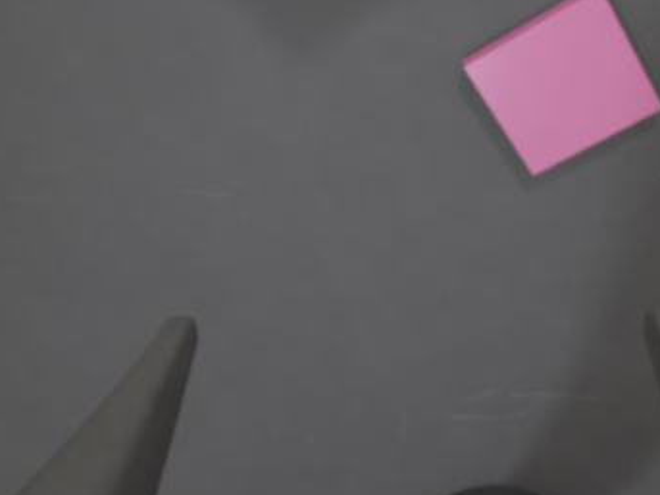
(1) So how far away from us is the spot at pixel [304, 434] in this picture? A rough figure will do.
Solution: Relative to the camera, the spot at pixel [304, 434] sits at a depth of 47 centimetres.
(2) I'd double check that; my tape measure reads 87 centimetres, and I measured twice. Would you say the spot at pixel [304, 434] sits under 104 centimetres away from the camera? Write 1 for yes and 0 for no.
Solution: 1
